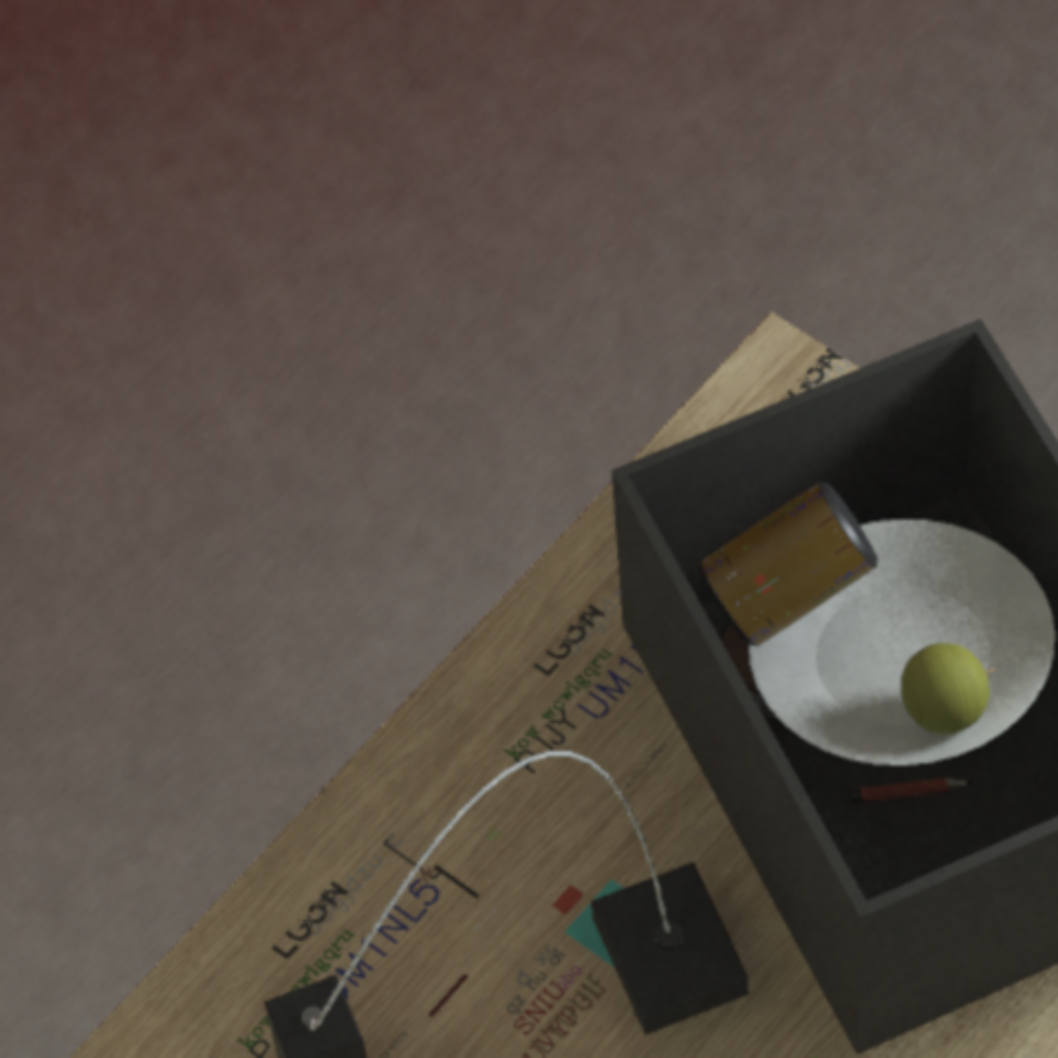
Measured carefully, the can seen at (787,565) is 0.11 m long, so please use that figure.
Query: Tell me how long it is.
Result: 0.11 m end to end.
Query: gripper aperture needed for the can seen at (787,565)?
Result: 0.07 m wide.
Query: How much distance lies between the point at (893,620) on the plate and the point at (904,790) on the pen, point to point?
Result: 0.14 m
